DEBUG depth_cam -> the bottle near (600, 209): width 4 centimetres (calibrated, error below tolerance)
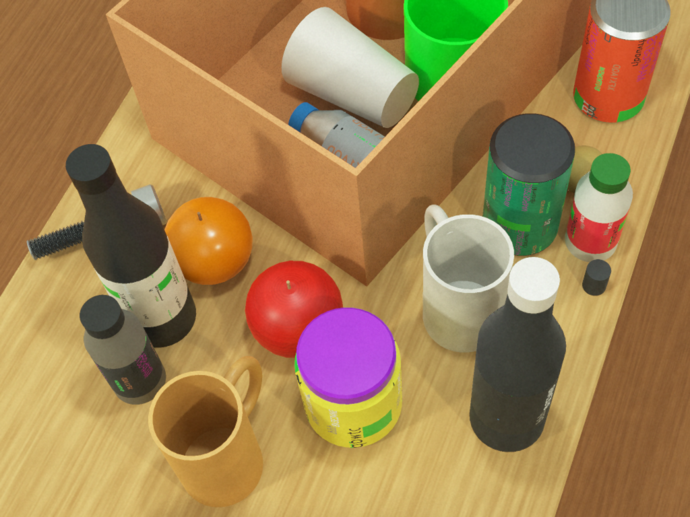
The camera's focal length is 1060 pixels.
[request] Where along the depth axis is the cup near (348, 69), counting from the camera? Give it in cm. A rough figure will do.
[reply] 87
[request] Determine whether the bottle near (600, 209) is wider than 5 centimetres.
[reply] No
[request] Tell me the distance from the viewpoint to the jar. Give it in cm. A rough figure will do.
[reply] 70
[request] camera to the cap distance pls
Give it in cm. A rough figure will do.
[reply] 80
